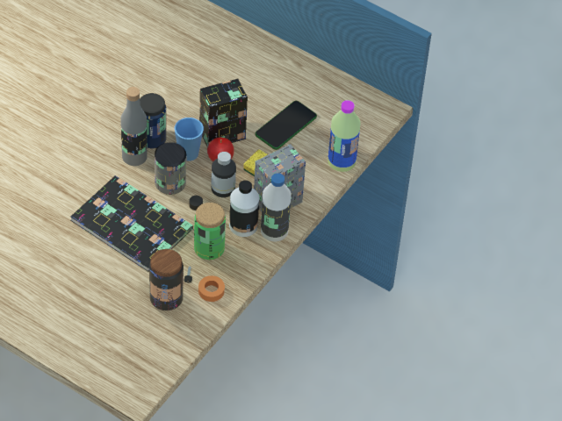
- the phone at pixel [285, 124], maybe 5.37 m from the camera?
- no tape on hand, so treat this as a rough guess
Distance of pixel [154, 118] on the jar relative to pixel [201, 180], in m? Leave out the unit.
0.18

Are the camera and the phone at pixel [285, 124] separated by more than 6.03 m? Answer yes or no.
No.

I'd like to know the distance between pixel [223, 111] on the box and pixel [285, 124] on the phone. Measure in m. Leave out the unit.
0.2

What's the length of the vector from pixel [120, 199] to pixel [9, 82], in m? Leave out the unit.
0.47

